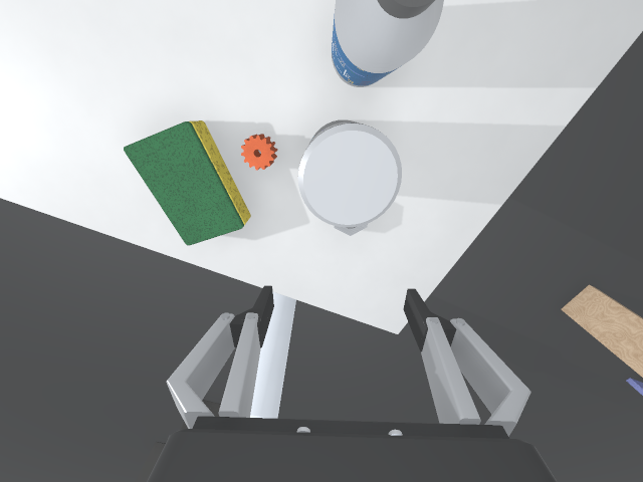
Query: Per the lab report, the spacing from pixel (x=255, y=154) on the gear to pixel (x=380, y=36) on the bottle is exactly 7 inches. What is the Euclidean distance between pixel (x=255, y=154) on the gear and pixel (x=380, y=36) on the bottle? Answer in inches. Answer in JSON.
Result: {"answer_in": 7}
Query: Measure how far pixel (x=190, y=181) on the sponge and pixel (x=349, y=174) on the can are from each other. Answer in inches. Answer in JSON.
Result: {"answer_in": 7}
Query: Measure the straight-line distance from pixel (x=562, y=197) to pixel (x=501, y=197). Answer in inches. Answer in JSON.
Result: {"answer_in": 47}
